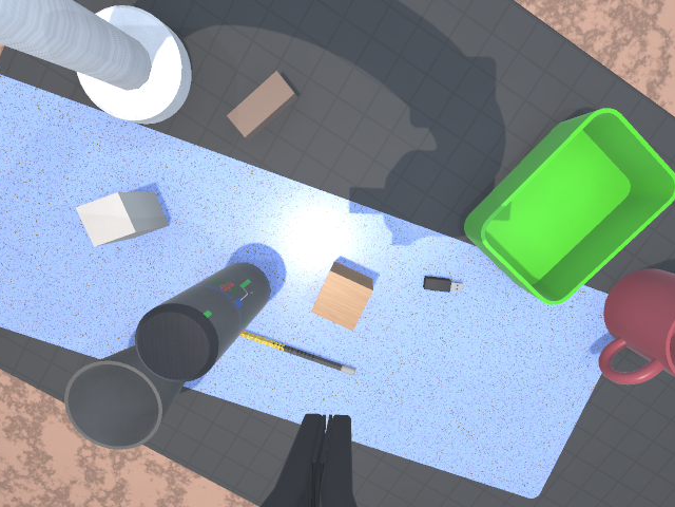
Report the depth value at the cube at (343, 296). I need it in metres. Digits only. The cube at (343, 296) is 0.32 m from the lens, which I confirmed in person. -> 0.32
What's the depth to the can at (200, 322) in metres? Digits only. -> 0.235
